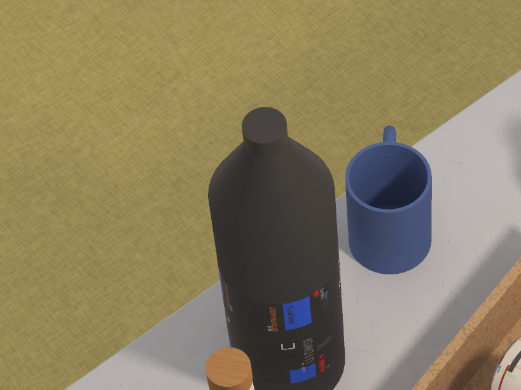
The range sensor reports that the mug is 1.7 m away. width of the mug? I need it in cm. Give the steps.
Distance from the camera ≈ 170.0 cm (given)
Edge pixels: (346, 199), (431, 199)
Apparent size = 431 - 346 = 85 px
Focal length ≈ 2170 px
True size = distance from the camera × apparent size / focal length = 170.0 × 85 / 2170 = 6.7 cm
